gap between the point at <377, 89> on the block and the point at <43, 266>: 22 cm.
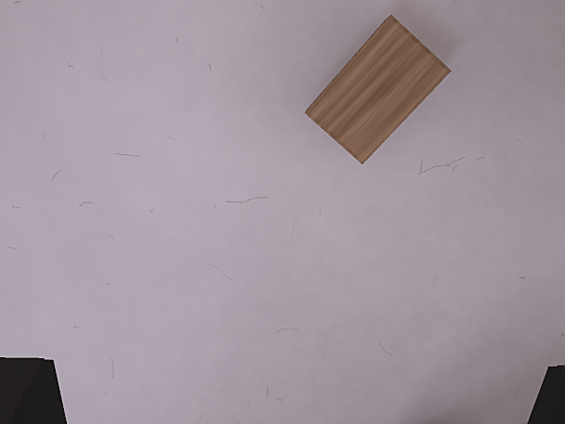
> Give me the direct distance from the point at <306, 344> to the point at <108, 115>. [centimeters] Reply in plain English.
In the real scene, the point at <306, 344> and the point at <108, 115> are separated by 17.5 cm, point to point.
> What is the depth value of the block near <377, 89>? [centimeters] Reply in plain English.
The camera is separated from the block near <377, 89> by 22.4 cm.
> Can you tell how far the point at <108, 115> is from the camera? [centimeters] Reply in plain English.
In camera coordinates, the point at <108, 115> has a depth of 26.2 cm.
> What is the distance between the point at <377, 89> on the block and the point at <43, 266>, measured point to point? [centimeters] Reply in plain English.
The vector from the point at <377, 89> on the block to the point at <43, 266> has a length of 22 cm.
